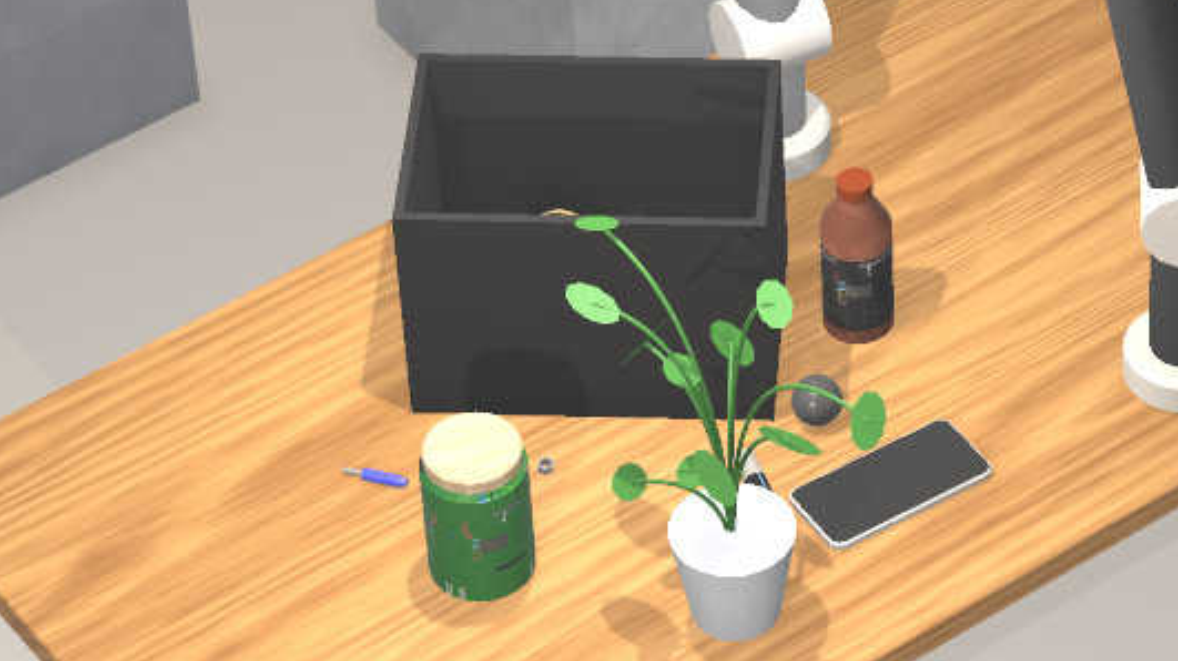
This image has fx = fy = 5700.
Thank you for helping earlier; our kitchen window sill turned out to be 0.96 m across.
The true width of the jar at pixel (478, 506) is 0.08 m.
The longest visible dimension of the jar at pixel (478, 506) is 0.15 m.
